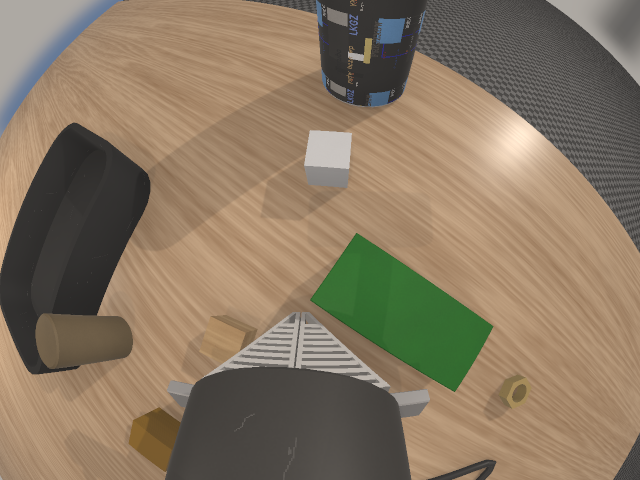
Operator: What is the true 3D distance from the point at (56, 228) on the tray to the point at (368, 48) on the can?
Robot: They're about 31.2 centimeters apart.
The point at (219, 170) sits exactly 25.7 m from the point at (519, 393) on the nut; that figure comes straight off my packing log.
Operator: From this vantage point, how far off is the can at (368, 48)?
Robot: About 11.9 centimeters.
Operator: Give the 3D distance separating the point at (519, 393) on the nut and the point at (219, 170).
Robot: About 25.7 centimeters, going by the photo. Is 25.7 m a typo?
